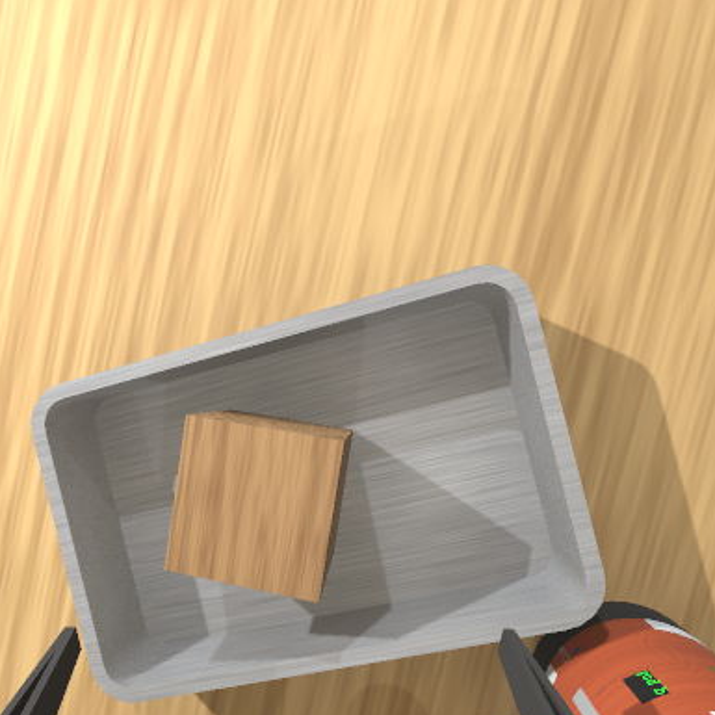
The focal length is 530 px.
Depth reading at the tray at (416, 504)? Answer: 20 centimeters
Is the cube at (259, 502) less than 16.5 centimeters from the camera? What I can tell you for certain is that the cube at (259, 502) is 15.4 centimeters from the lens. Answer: yes
